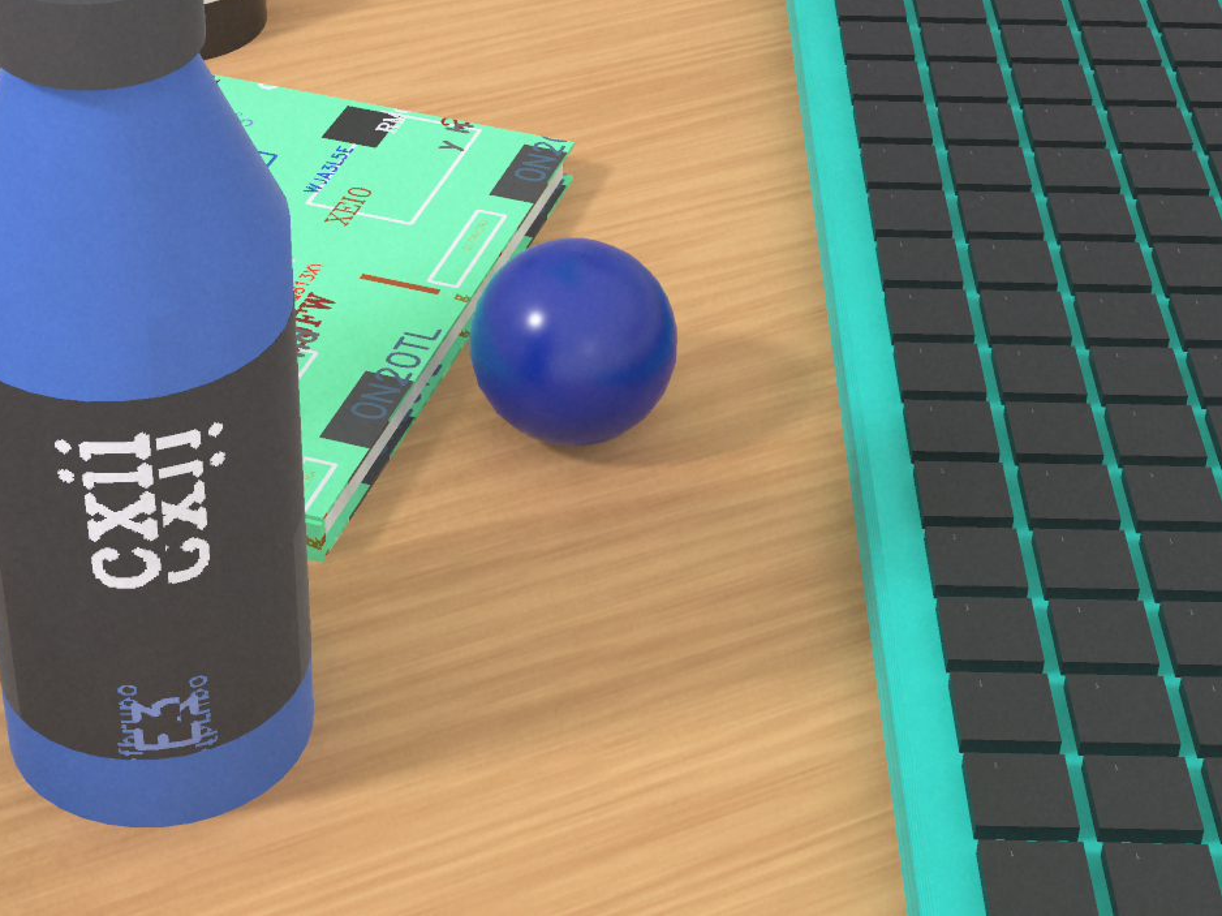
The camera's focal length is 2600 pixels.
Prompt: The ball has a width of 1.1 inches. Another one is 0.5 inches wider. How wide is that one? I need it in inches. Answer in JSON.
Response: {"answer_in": 1.6}

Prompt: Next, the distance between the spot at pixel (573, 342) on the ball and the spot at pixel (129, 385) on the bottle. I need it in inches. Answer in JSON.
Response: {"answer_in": 3.6}

